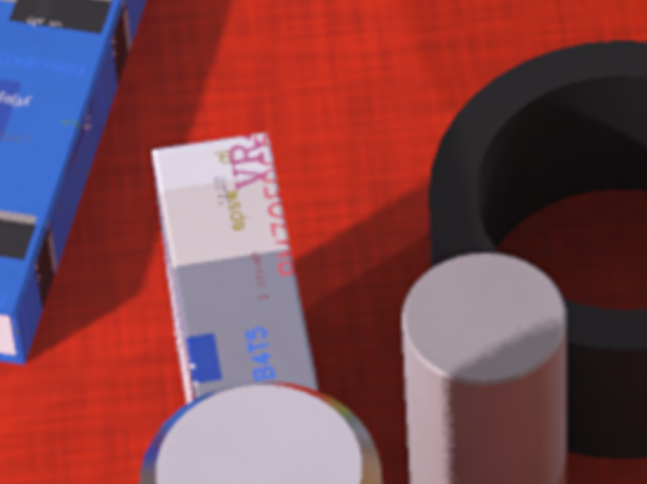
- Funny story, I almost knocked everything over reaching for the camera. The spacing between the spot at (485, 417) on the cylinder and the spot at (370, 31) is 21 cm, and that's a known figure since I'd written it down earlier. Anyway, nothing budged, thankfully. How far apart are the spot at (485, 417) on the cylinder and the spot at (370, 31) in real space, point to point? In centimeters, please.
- 21 cm
